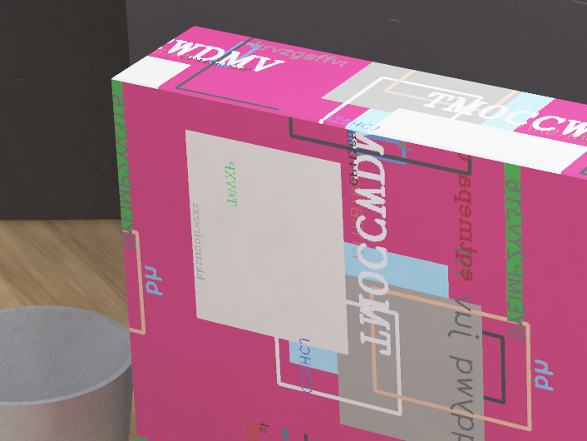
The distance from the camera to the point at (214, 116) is 1.3 m.
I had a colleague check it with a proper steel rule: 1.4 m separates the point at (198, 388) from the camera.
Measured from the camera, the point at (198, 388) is 1.4 m away.
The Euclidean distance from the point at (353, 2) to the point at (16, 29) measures 0.4 m.
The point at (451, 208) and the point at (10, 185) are 0.6 m apart.
